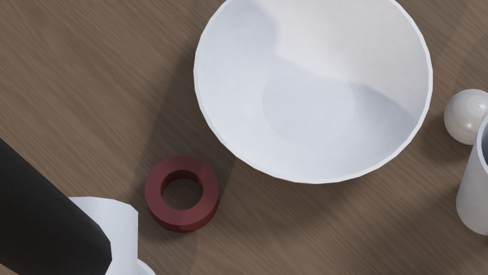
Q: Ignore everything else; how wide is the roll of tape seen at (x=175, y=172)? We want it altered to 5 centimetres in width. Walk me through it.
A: Depth ~ 70.7 cm
Edges: (146, 200), (218, 187)
Apparent size = sqrt((218 - 146)**2 + (200 - 187)**2) = 73 px
Focal length ~ 950 px
True size = depth * apparent size / focal length = 70.7 * 73 / 950 = 5.4 cm
